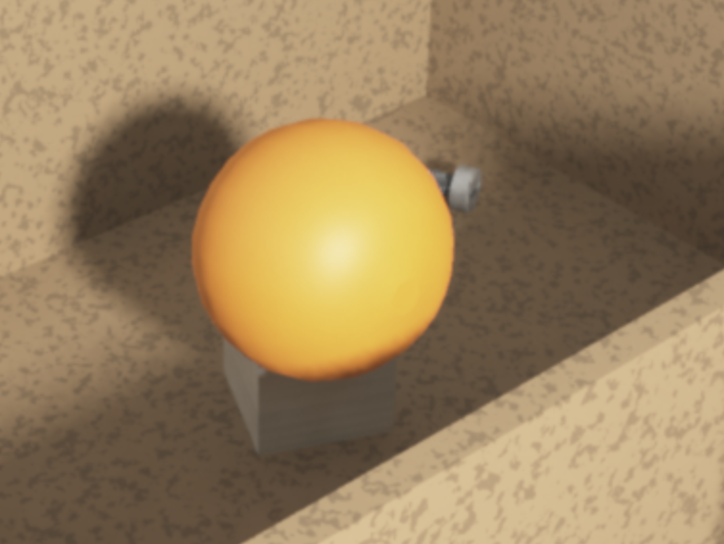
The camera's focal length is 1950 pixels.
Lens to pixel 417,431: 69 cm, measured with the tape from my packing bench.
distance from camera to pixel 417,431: 69 cm
